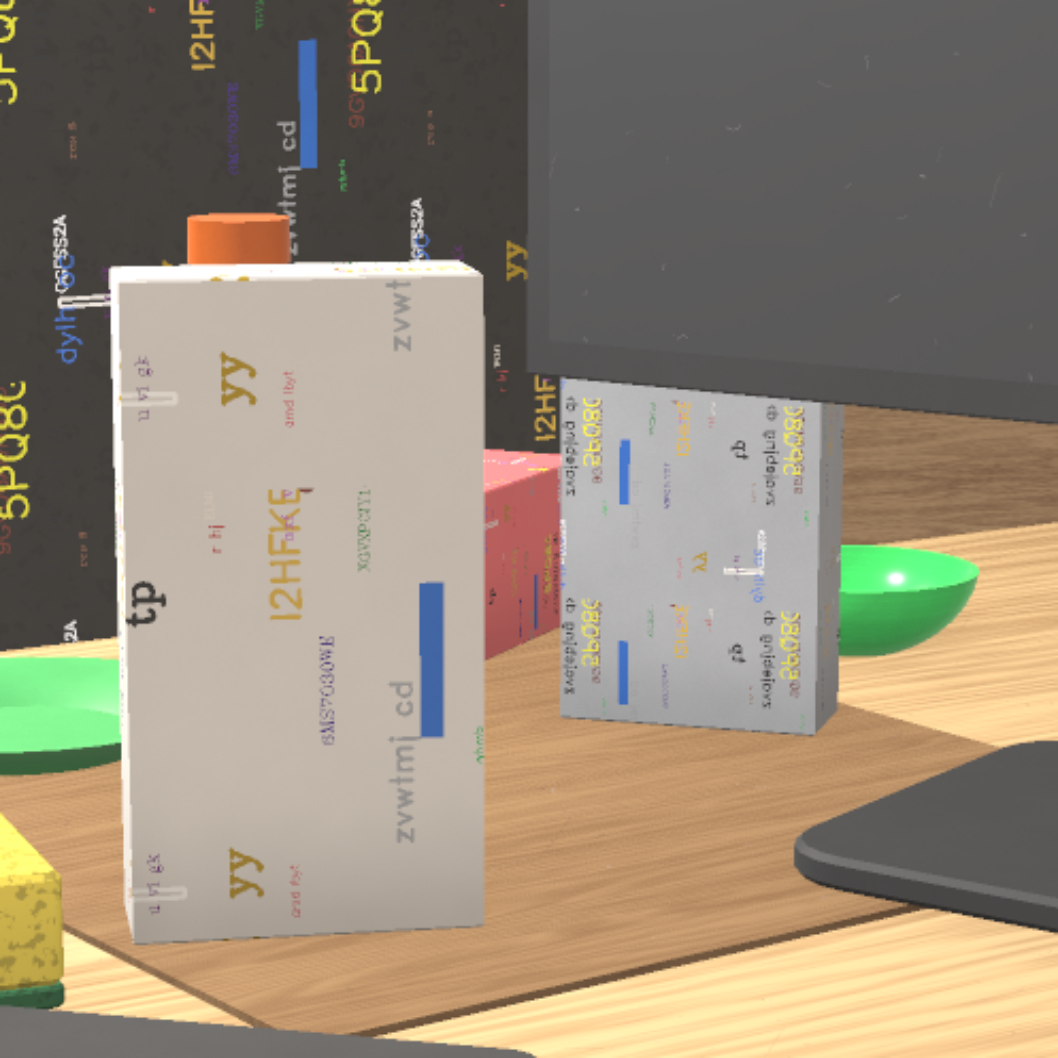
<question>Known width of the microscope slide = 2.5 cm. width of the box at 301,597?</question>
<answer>9.8 cm</answer>
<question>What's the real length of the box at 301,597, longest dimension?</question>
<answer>18.2 cm</answer>
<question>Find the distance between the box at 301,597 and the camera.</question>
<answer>87.1 cm</answer>
